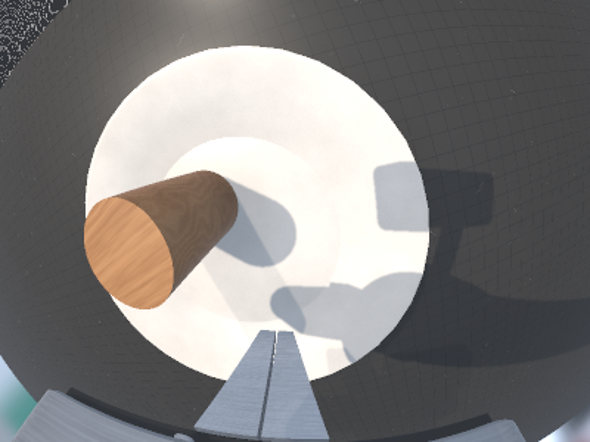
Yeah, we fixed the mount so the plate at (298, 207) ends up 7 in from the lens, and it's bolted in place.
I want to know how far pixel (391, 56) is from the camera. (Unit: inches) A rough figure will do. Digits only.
6

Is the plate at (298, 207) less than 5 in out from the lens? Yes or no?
no

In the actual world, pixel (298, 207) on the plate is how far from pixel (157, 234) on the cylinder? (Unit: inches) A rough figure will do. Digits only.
4

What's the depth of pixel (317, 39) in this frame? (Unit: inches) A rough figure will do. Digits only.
6

